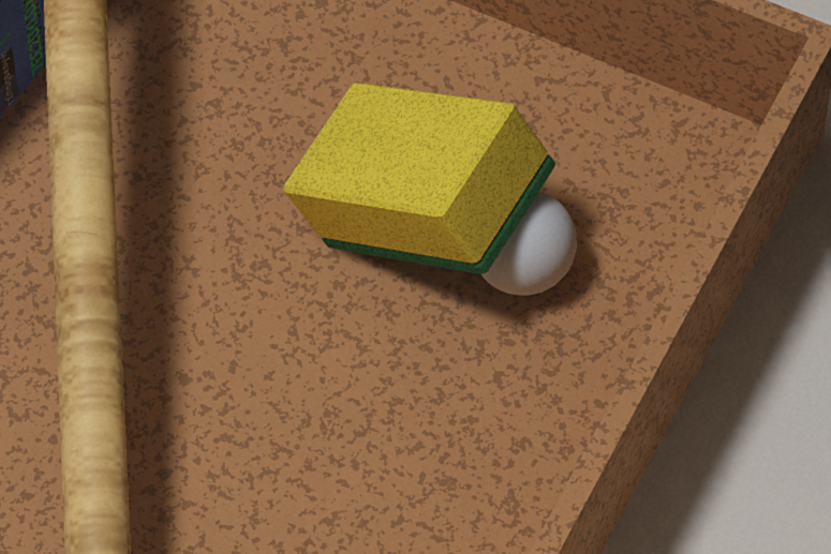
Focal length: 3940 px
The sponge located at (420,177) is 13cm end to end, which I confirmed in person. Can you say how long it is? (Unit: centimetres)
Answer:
13cm
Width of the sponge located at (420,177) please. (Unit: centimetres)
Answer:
approx. 9cm
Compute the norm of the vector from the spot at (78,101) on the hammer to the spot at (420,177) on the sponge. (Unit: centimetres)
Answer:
approx. 18cm
